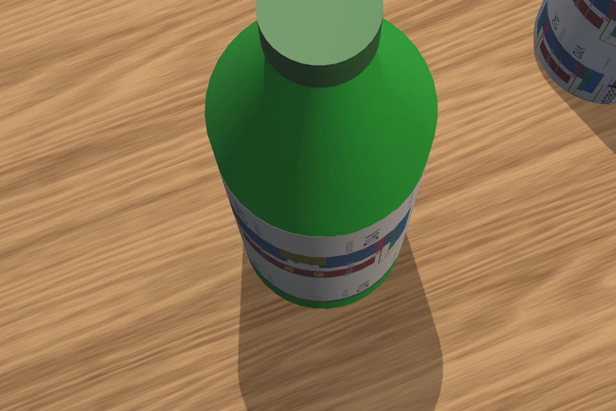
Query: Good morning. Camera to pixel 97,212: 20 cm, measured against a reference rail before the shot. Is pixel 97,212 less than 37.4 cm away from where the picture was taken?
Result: Yes
